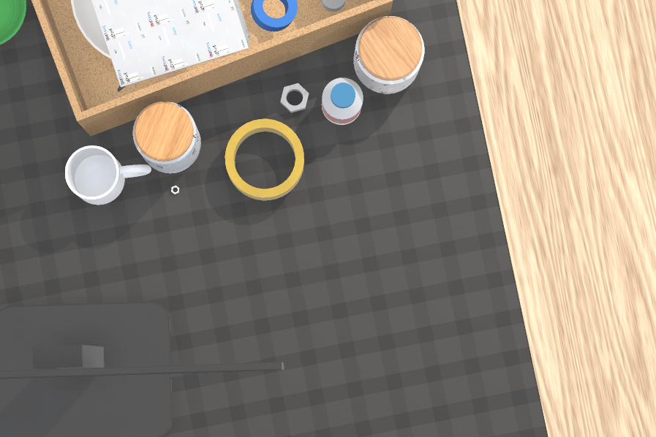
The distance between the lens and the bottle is 2.67 m.
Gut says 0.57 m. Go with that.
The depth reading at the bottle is 2.67 m.
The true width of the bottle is 0.05 m.
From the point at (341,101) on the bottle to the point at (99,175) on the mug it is 0.33 m.
